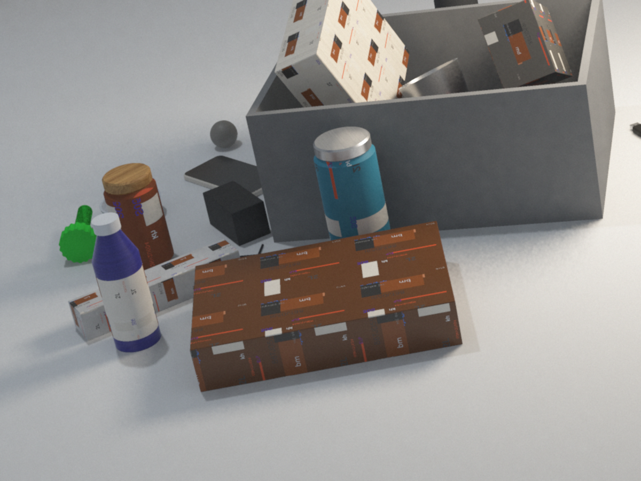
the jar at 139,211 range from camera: 2 m
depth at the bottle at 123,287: 1.8 m
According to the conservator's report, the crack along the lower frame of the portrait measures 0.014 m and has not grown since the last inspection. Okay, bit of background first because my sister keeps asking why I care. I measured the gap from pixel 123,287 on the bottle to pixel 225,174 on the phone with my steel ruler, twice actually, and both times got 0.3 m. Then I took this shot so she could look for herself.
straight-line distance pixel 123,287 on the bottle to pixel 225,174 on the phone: 0.3 m
